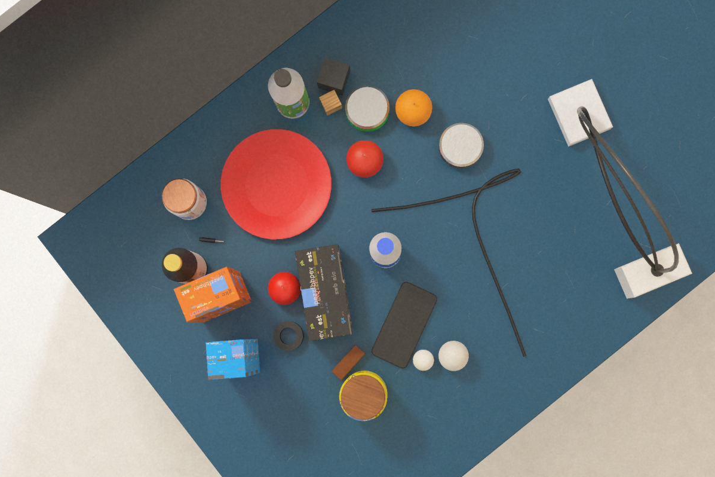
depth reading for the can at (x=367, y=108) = 6.7 ft
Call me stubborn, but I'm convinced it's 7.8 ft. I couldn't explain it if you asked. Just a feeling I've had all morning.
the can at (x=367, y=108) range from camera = 6.7 ft
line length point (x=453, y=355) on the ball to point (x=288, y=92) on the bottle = 1.9 ft
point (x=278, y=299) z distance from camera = 6.6 ft
